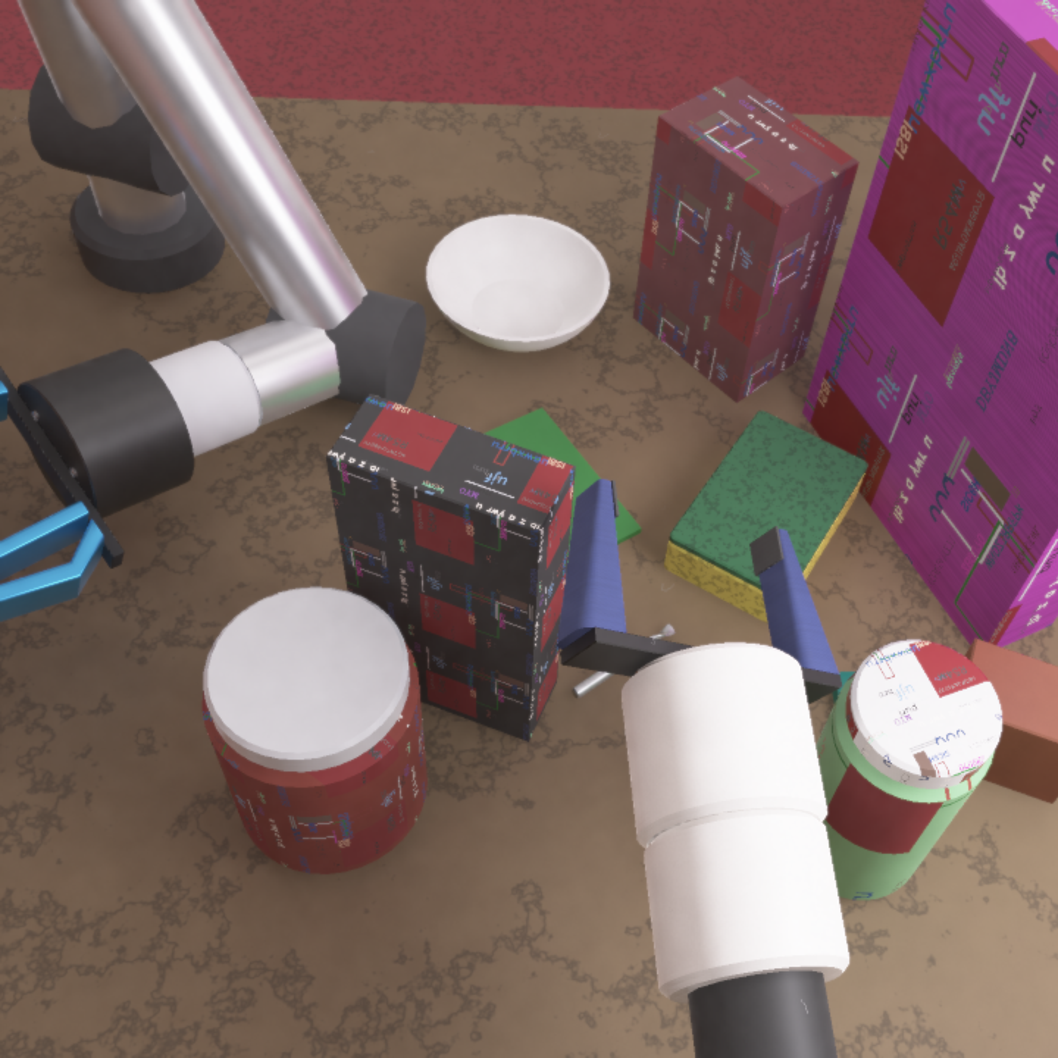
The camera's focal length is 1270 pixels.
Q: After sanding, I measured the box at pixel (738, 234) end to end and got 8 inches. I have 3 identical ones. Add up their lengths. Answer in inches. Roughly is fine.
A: 24 inches
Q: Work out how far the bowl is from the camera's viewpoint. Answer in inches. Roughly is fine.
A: 39 inches
